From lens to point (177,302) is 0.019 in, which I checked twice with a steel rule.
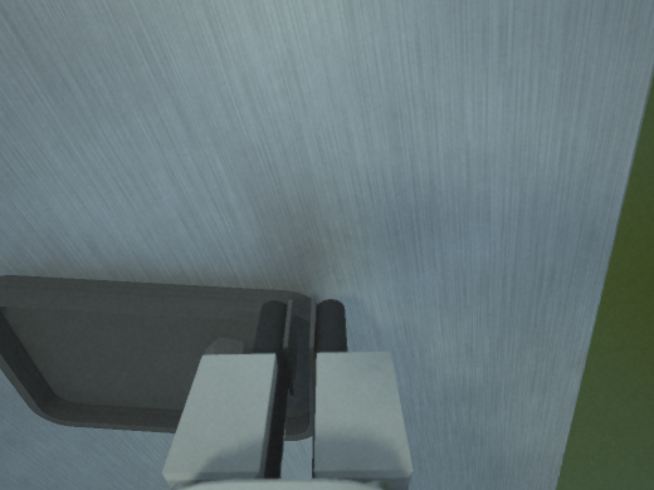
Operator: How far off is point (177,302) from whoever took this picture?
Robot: Roughly 5.5 in. The 0.019 in figure must have the wrong number or unit.
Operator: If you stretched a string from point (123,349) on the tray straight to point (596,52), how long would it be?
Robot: 8 in
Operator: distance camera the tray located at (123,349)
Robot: 6.5 in
